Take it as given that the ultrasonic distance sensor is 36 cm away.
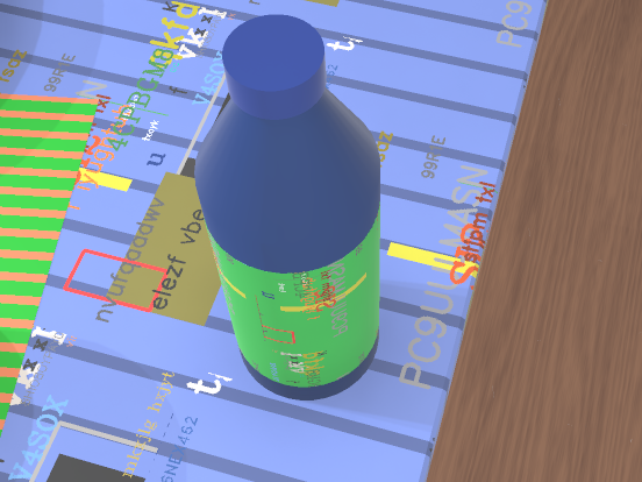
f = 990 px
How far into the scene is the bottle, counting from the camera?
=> 31.4 cm
